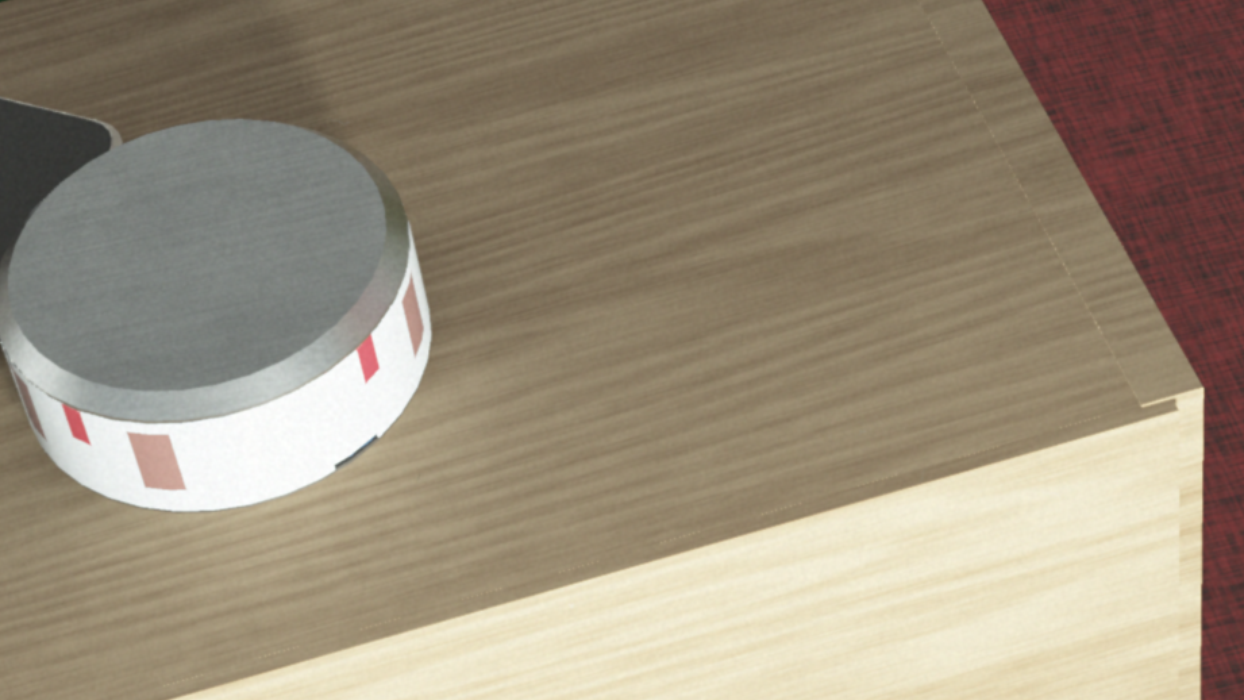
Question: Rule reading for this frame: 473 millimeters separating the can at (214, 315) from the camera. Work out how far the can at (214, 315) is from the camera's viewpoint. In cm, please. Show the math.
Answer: Depth = 47.3 cm (as stated)
So the depth is 47.3 cm.
